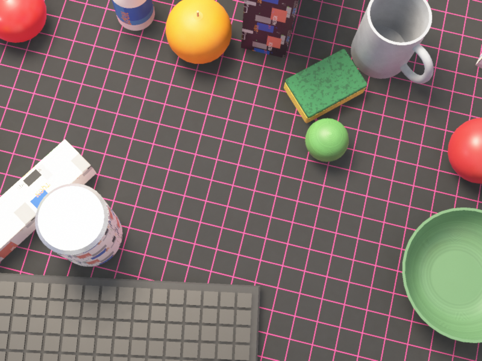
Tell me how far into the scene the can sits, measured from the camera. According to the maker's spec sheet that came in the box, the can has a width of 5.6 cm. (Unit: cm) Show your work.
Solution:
True size = 5.6 cm, as given
Opposite edges: (53, 251), (104, 200)
Apparent size = √((104 - 53)² + (251 - 200)²) = 72 px
Focal length ≈ 670 px
Depth = focal length × true size / apparent size = 670 × 5.6 / 72 = 52.1 cm
